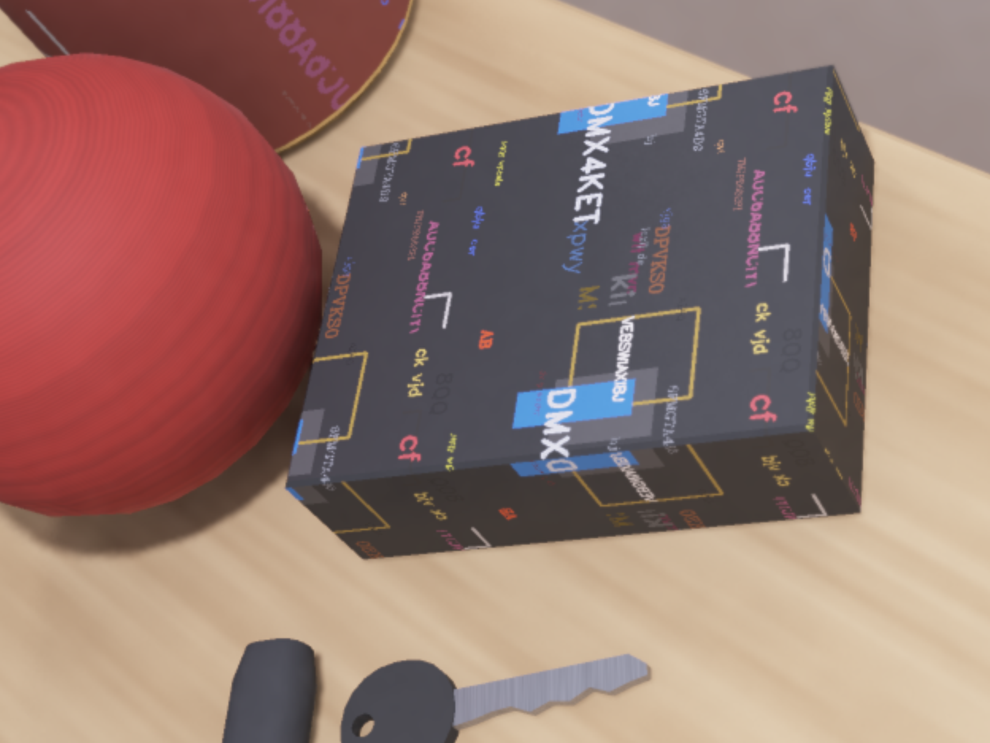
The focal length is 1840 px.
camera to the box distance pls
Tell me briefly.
29.4 centimetres from the camera.

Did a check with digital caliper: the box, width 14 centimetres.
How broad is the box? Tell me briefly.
Using the given value, 14 centimetres.

